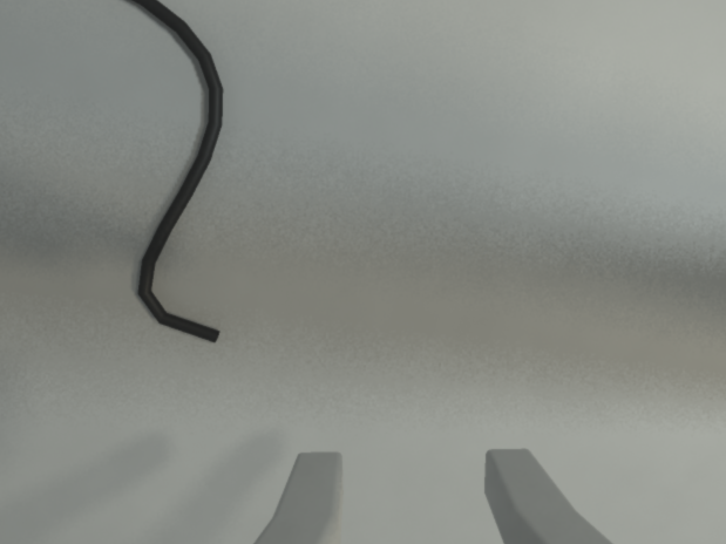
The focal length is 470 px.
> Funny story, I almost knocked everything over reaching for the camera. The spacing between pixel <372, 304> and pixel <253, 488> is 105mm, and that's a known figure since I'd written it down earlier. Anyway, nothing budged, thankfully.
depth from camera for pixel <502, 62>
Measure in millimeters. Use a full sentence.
The camera is separated from pixel <502, 62> by 181mm.
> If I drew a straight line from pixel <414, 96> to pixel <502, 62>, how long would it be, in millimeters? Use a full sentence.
Taking depth into account, pixel <414, 96> and pixel <502, 62> are 36mm apart.
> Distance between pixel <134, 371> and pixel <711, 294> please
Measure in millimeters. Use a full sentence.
The 3D distance between pixel <134, 371> and pixel <711, 294> comes to 253mm.
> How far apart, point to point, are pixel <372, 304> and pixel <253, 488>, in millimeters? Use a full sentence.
The 3D distance between pixel <372, 304> and pixel <253, 488> comes to 105mm.
